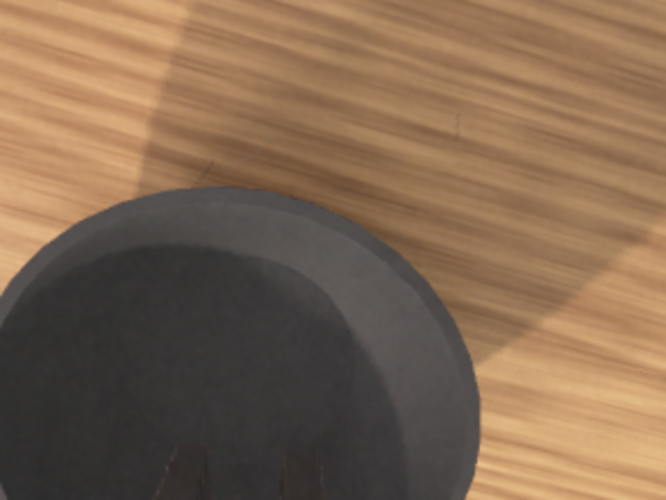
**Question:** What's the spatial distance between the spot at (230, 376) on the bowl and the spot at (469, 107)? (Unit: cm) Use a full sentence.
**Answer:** Taking depth into account, the spot at (230, 376) on the bowl and the spot at (469, 107) are 8.3 cm apart.

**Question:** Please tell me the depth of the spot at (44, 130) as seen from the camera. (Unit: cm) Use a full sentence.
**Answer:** The distance between the lens and the spot at (44, 130) is 21.2 cm.

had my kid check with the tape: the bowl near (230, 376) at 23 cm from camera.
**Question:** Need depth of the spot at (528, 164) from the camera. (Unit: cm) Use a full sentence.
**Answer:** The z-distance from the camera to the spot at (528, 164) is 21.8 cm.

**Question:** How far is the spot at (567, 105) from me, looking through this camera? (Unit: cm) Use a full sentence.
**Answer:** The camera sees the spot at (567, 105) at a depth of 21.3 cm.

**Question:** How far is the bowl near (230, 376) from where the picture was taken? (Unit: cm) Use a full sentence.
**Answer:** The camera sees the bowl near (230, 376) at a depth of 23 cm.

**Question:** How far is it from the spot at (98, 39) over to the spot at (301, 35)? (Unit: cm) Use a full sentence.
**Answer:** A straight line from the spot at (98, 39) to the spot at (301, 35) would be 4.3 cm long.

